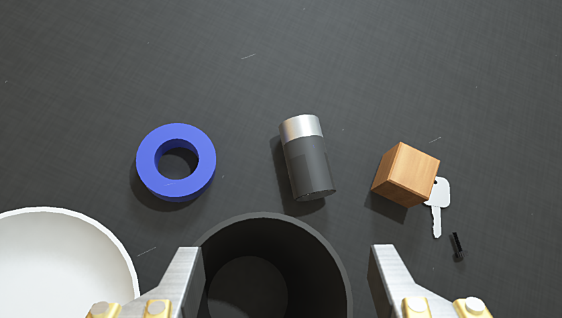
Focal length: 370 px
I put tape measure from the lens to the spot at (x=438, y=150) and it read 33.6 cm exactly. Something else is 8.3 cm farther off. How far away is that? 41.9 cm
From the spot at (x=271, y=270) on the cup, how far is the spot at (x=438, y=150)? 18.4 cm
